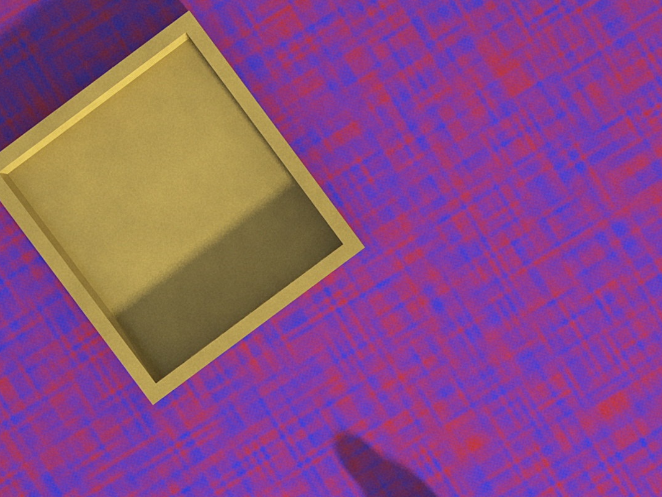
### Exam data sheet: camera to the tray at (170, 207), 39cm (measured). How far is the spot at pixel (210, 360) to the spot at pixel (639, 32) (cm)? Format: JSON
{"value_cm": 17.1}

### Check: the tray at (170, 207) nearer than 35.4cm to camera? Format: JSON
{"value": false}

